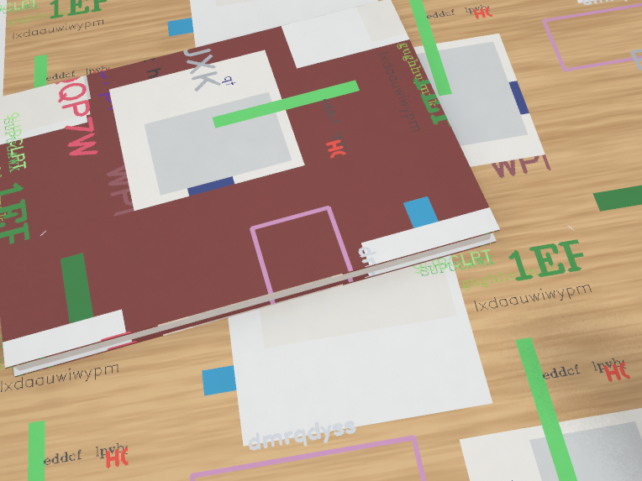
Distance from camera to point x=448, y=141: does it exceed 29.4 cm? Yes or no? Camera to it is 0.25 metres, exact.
no
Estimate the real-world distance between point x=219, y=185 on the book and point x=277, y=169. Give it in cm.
1.8
